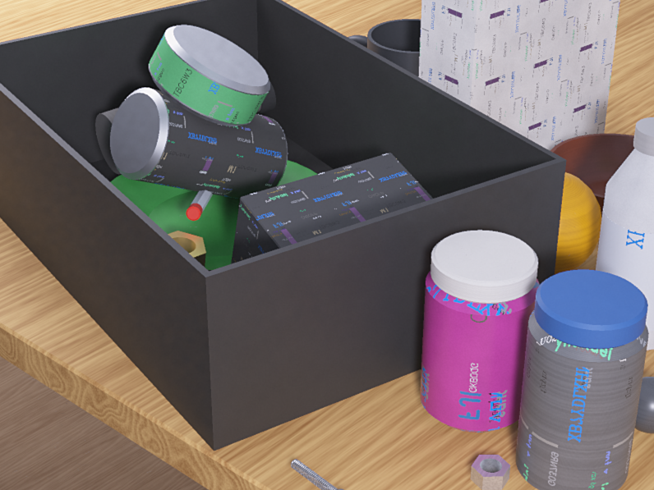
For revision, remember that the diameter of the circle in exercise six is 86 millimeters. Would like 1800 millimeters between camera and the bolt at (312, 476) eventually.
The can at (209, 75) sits 938 millimeters from the camera.
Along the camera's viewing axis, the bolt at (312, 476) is 766 millimeters out.
